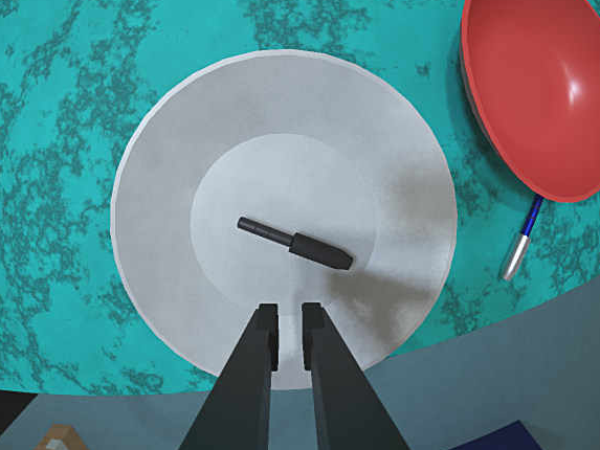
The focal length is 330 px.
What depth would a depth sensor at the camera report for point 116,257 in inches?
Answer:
~6 inches.
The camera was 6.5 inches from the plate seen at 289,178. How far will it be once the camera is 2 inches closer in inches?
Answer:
4.5 inches.
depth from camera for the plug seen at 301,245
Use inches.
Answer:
~6.3 inches.
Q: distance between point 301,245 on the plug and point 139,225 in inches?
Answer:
~3.3 inches.
